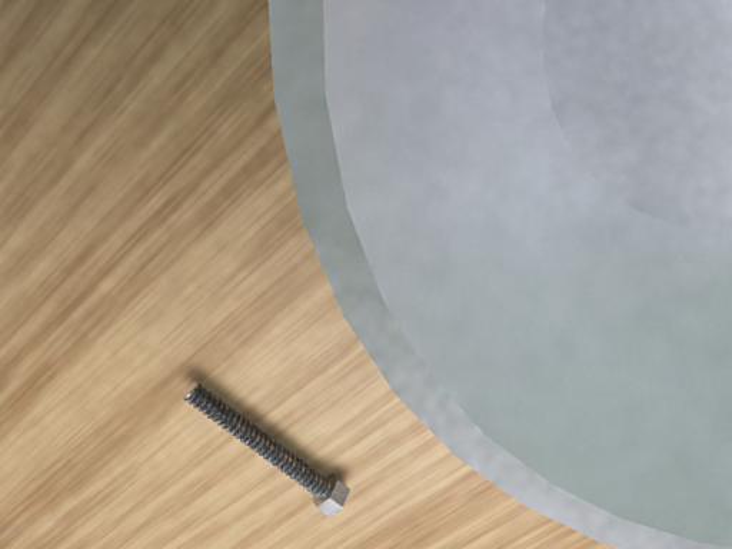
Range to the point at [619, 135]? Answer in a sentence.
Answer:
In camera coordinates, the point at [619, 135] has a depth of 6.2 centimeters.
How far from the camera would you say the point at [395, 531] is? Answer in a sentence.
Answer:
The distance between the lens and the point at [395, 531] is 9.4 centimeters.
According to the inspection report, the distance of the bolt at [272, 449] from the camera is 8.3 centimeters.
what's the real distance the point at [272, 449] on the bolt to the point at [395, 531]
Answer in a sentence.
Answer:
The distance from the point at [272, 449] on the bolt to the point at [395, 531] is 2.5 centimeters.
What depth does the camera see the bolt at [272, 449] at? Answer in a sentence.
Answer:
The depth of the bolt at [272, 449] is 8.3 centimeters.
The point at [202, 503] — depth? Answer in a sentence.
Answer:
The range from the camera to the point at [202, 503] is 9.2 centimeters.
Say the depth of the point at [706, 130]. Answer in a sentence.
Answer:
The depth of the point at [706, 130] is 6.1 centimeters.
